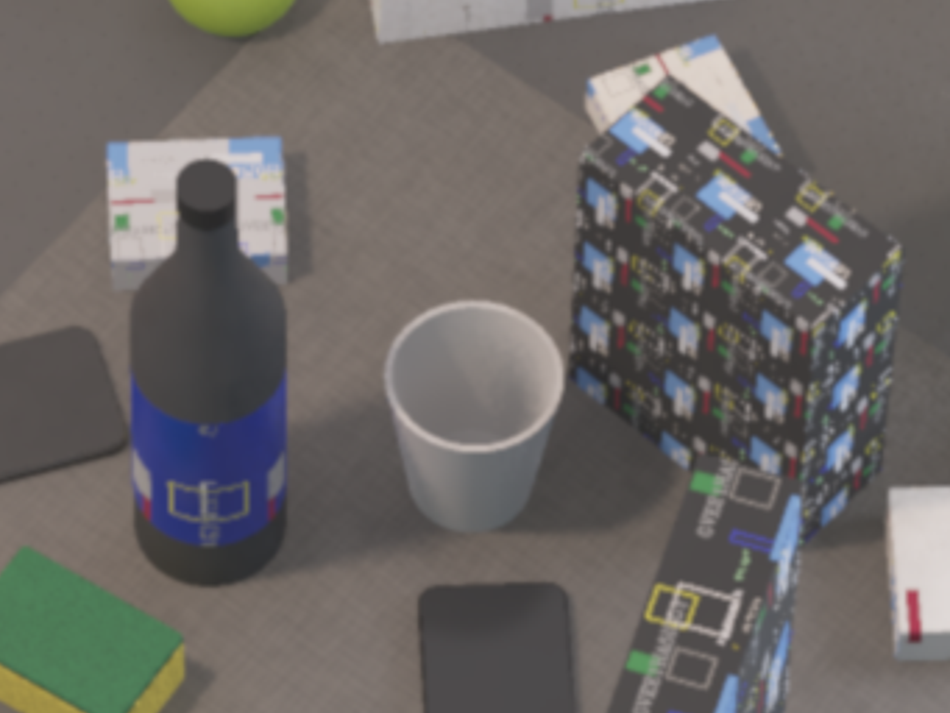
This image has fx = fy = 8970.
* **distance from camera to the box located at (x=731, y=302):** 4.34 metres
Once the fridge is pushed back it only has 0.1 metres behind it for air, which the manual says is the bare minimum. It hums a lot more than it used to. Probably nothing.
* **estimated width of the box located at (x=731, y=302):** 0.2 metres
